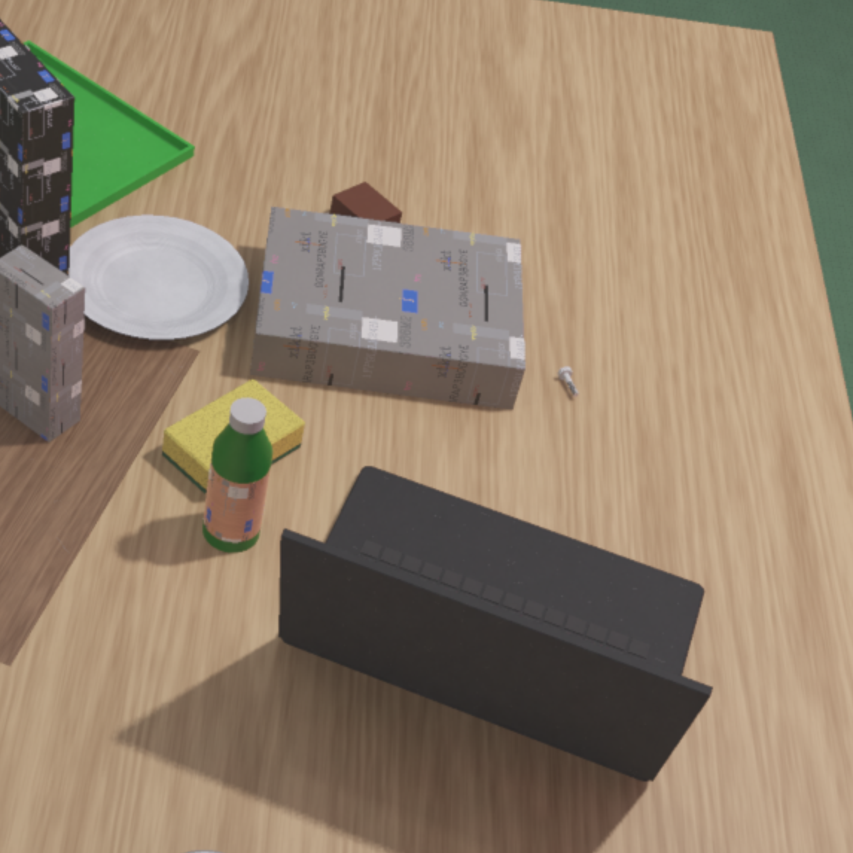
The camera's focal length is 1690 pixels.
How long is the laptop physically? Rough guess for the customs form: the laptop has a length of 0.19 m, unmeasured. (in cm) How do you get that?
Distance ≈ 123.2 cm
Opposite edges: (281, 533), (709, 697)
Apparent size = √((709 - 281)² + (697 - 533)²) = 458 px
Actual size = distance × apparent size / focal length = 123.2 × 458 / 1690 = 33.4 cm
